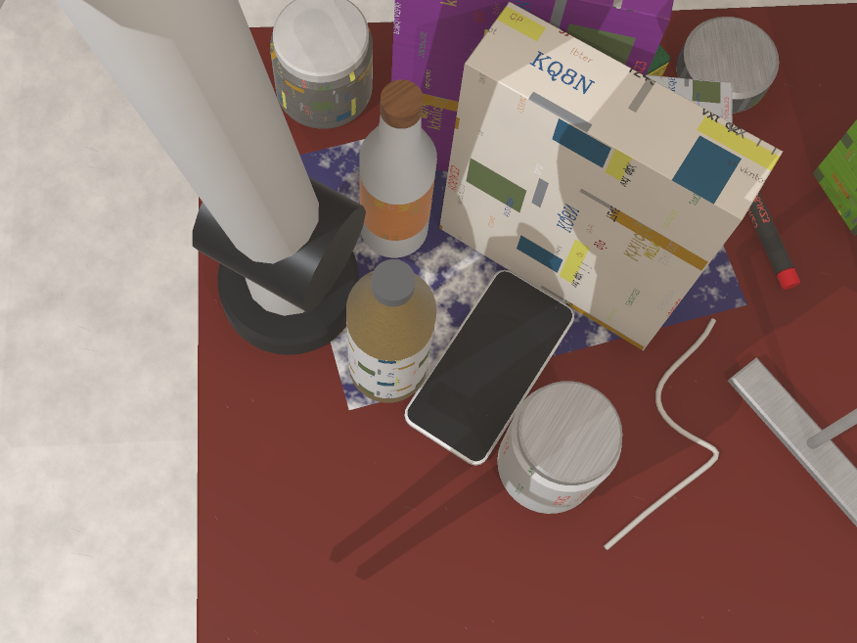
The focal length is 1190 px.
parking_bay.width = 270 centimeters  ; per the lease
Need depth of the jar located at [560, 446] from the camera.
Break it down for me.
Real size ≈ 7.9 cm
Edges: (511, 423), (609, 472)
Size in pixels = √((609 - 511)² + (472 - 423)²) = 110 px
Depth = focal length · real size / size in pixels = 1190 · 7.9 / 110 = 85.5 cm
